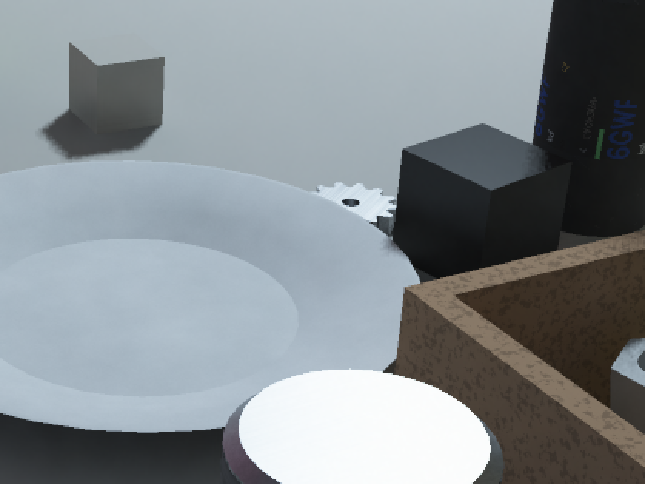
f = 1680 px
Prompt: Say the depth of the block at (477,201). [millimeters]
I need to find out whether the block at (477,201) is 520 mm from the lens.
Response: I'd estimate 734 mm.

